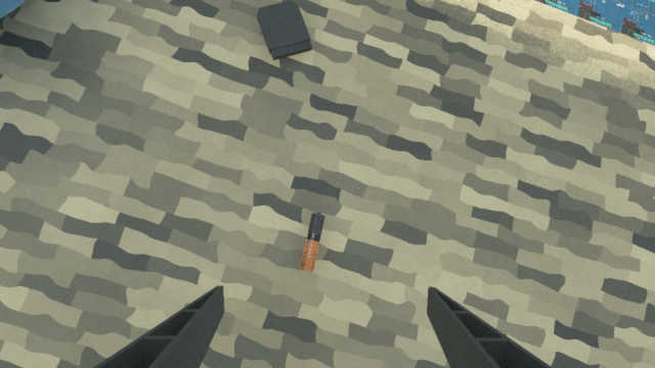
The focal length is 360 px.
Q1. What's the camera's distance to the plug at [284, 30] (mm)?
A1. 306

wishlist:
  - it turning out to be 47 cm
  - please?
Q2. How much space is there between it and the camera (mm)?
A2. 306

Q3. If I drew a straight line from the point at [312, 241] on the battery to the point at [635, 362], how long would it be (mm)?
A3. 286

